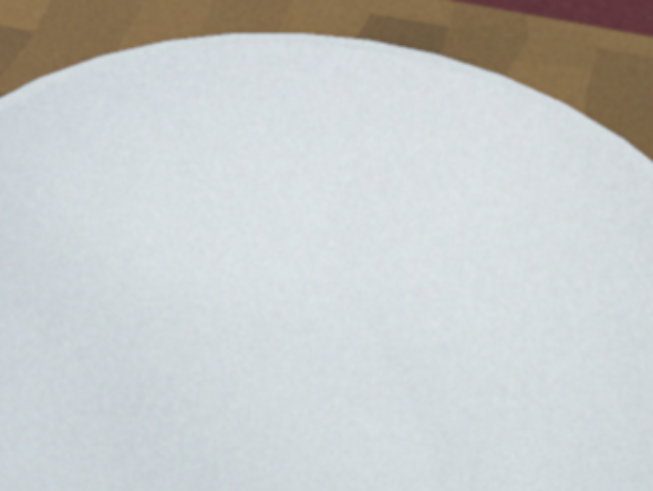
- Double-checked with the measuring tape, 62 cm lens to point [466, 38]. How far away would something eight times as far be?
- That comes to 496 cm.
